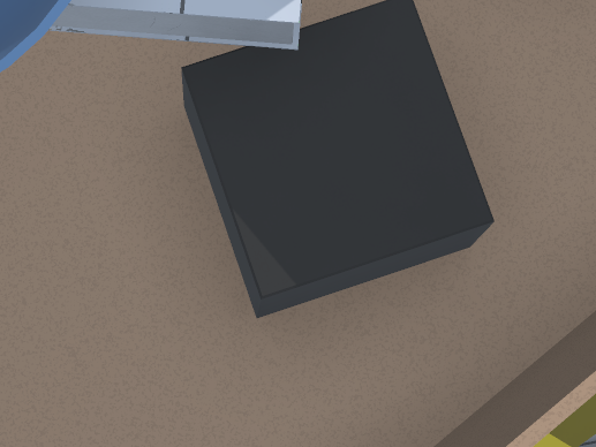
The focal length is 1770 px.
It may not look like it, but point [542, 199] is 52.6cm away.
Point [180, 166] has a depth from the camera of 52.3cm.
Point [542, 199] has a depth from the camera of 52.6cm.
